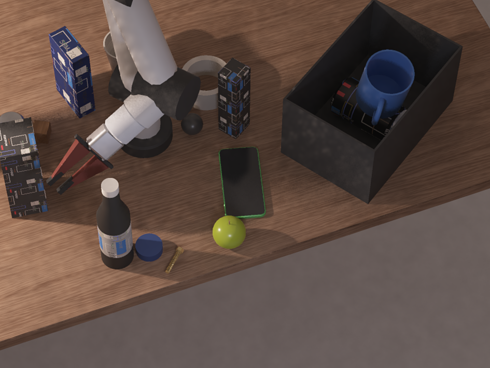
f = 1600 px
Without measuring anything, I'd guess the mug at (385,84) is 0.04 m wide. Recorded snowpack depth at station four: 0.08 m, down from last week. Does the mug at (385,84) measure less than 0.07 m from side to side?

no

